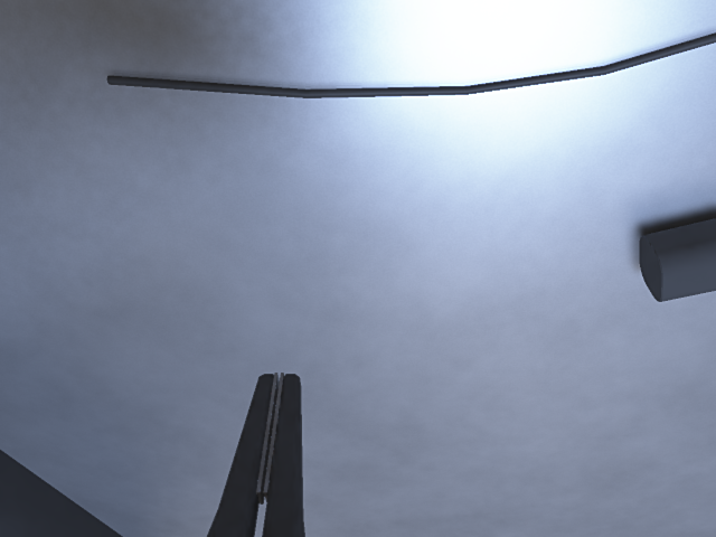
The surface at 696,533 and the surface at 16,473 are 24.4 inches apart.
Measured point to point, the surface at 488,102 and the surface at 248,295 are 6.2 inches apart.
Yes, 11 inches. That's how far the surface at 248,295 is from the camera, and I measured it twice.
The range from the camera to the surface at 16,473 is 18.2 inches.
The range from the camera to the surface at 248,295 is 11 inches.
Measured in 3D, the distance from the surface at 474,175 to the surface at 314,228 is 3.1 inches.
